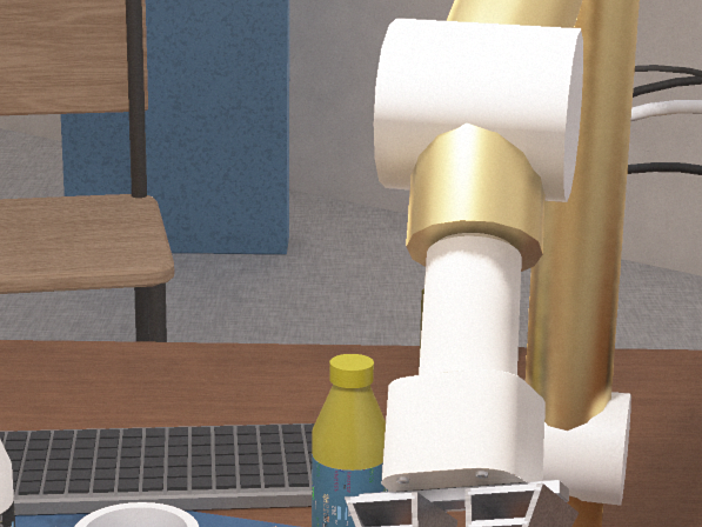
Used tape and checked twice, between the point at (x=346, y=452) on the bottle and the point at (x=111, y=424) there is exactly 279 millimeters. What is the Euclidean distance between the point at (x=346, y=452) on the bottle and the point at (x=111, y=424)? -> 279 millimeters
